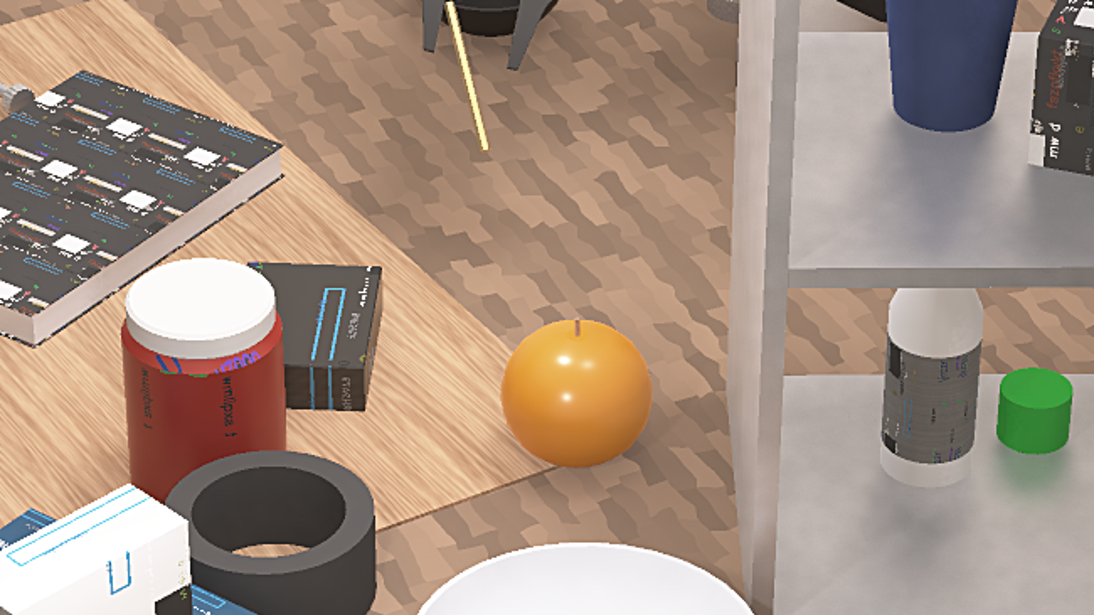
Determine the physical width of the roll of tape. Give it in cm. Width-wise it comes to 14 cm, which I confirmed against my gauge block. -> 14 cm.
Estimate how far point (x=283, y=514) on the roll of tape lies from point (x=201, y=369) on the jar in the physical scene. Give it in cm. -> ~11 cm.
